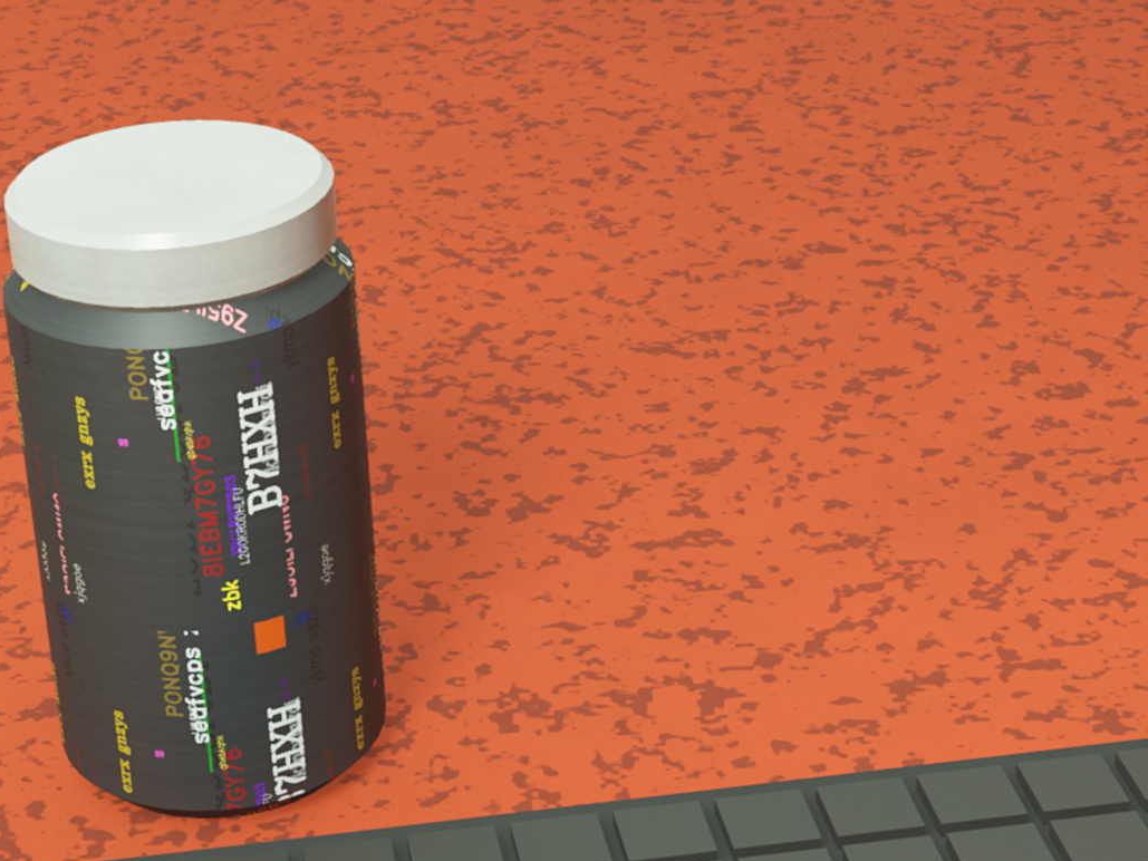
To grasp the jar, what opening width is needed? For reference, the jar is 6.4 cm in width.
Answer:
6.4 cm
